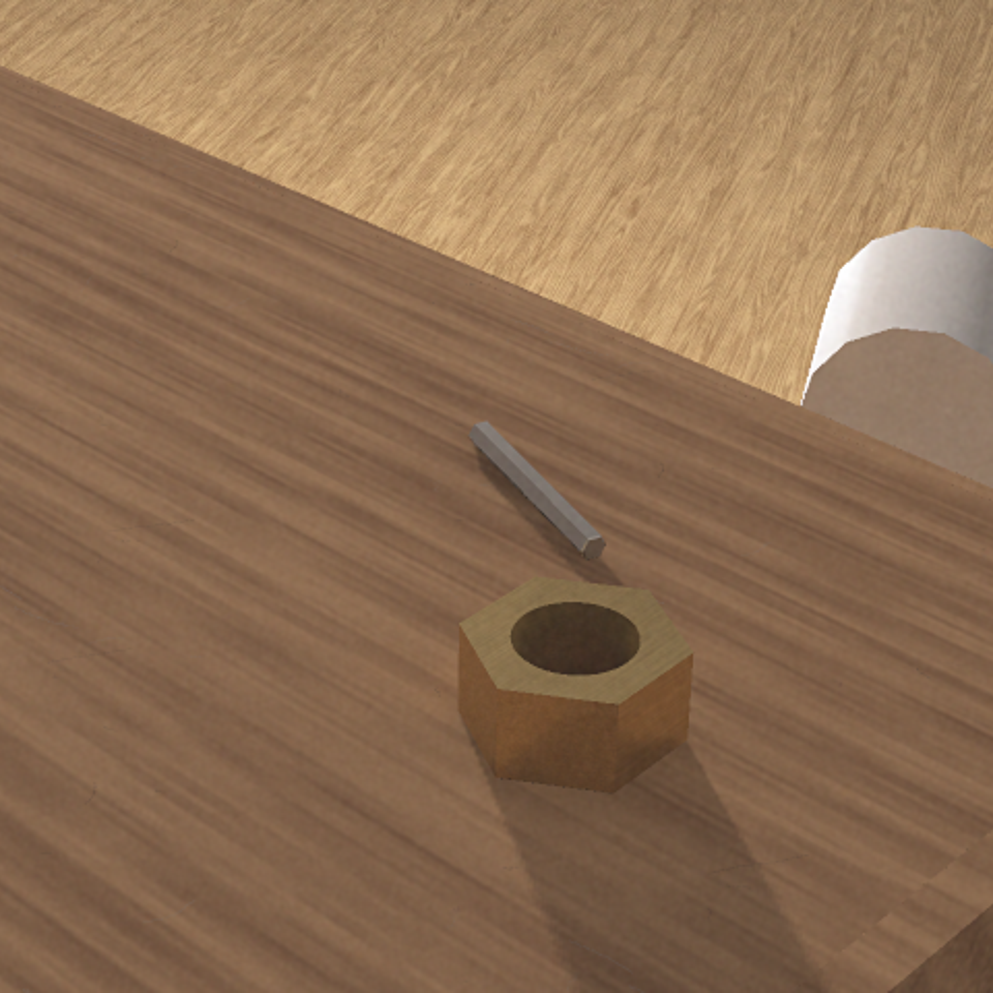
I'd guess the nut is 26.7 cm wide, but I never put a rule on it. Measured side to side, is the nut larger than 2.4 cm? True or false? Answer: true
